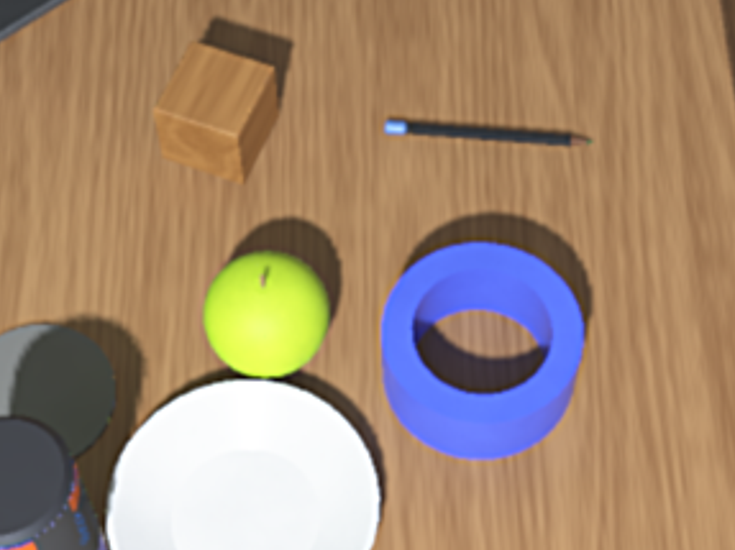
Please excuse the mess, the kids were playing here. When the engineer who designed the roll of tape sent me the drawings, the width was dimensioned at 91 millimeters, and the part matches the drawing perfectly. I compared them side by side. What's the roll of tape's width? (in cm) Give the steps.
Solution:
Physical size: about 9.1 cm (as stated)
No estimate is needed, so the answer is 9.1 cm.
